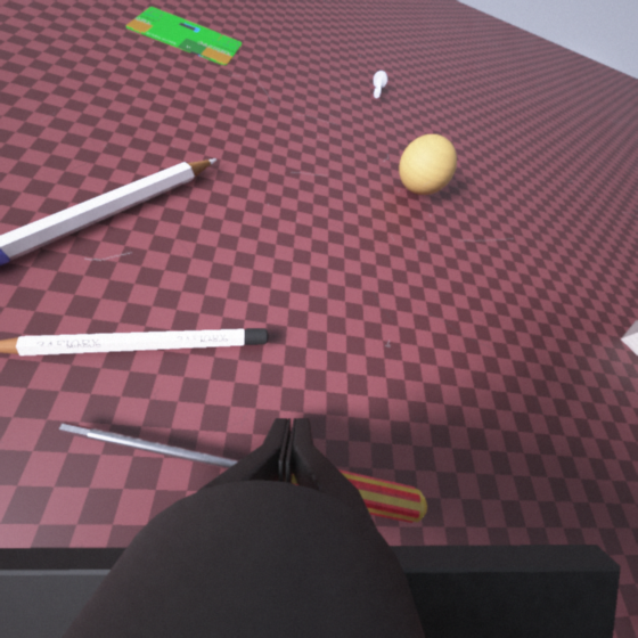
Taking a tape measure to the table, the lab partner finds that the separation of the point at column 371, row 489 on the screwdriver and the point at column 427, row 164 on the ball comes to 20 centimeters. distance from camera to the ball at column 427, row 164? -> The depth is 21 centimeters.
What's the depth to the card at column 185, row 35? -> It's 26.2 centimeters away.
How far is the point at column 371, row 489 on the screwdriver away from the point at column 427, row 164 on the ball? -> It's 20 centimeters, as stated.
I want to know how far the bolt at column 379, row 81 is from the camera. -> 30.1 centimeters.
